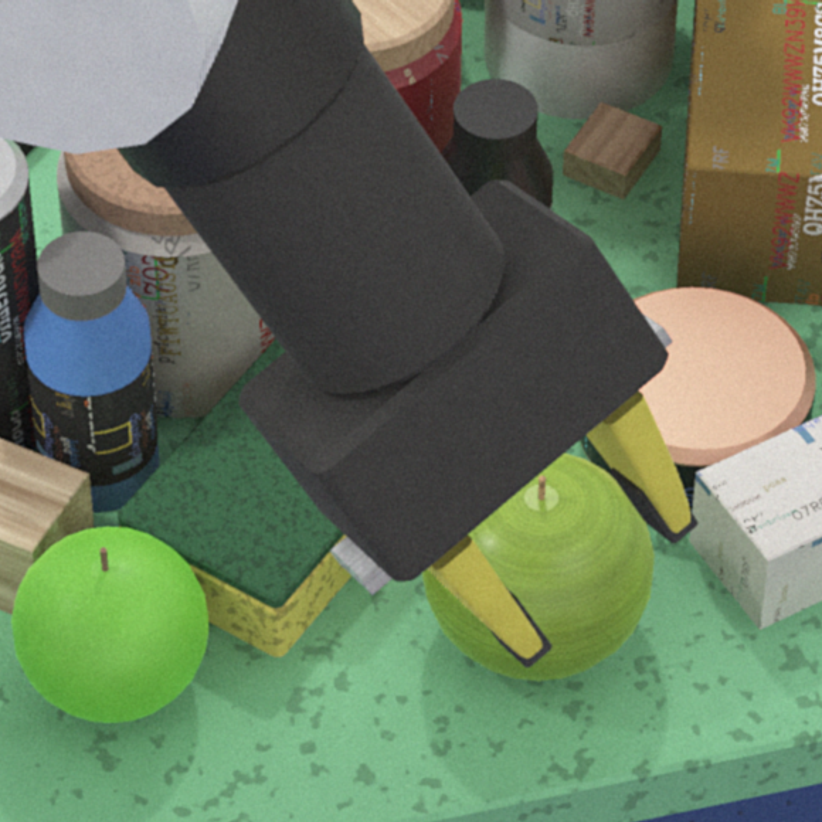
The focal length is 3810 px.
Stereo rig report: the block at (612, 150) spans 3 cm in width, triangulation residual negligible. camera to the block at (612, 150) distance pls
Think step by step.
Actual span = 3.0 cm (as stated)
Endpoints: (576, 136), (649, 165)
Apparent span = √((649 − 576)² + (165 − 136)²) = 79 px
Depth = focal length × actual span ÷ apparent span = 3810 × 3.0 ÷ 79 = 144.7 cm
